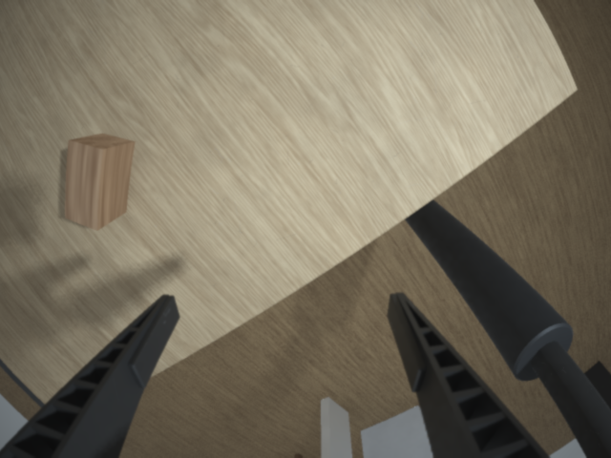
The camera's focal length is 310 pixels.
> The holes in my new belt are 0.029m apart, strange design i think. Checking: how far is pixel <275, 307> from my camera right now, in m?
1.389
